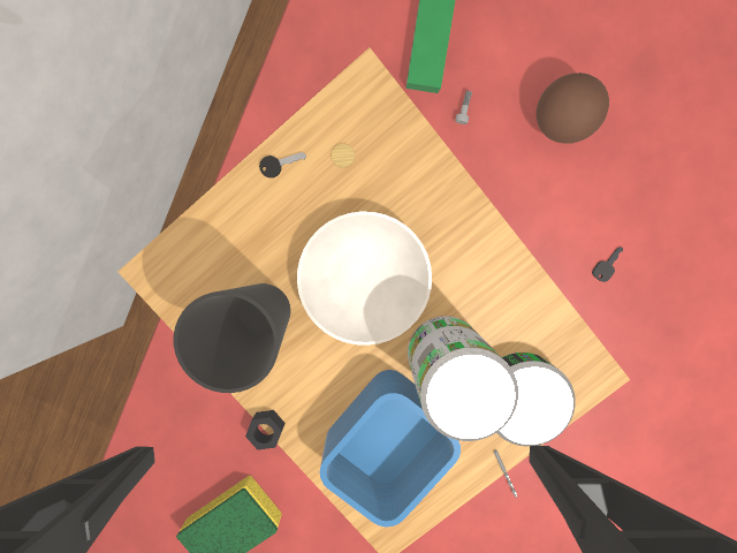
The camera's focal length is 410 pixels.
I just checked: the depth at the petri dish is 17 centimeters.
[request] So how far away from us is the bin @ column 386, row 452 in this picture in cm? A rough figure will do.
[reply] 43
